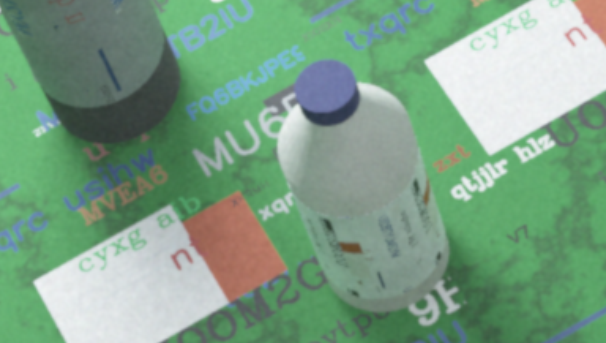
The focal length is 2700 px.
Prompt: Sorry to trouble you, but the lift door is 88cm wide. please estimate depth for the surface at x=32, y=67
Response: It's roughly 147cm from the lens.

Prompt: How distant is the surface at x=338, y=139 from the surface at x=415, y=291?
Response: That's roughly 14cm.

